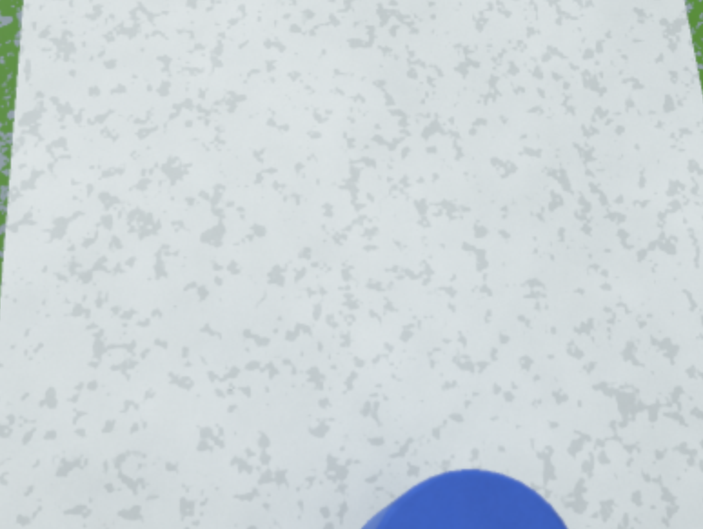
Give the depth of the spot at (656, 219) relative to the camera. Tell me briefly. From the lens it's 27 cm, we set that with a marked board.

The depth is 27 cm.

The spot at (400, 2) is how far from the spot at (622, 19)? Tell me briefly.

I get 7.2 cm.

